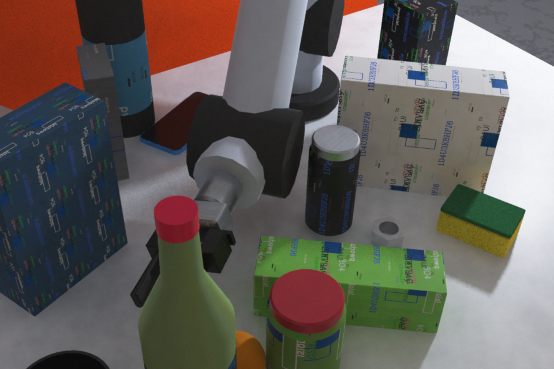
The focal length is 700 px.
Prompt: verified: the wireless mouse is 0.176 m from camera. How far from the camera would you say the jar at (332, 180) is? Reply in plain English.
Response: Its depth is about 0.826 m.

